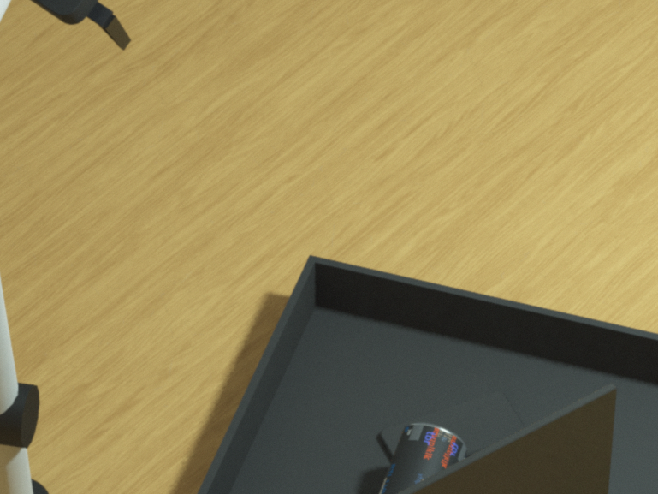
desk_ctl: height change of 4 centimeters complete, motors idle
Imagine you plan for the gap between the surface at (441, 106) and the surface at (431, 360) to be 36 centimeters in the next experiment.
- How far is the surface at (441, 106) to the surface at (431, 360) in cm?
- roughly 43 centimeters
